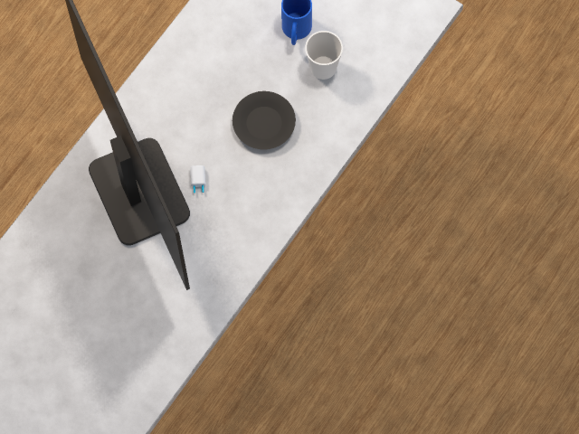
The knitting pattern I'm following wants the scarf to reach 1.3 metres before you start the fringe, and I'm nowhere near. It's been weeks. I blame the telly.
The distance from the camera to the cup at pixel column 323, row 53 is 4.3 metres.
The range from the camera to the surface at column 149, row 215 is 4.1 metres.
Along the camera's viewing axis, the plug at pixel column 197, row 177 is 4.2 metres out.
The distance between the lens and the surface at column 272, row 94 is 4.2 metres.
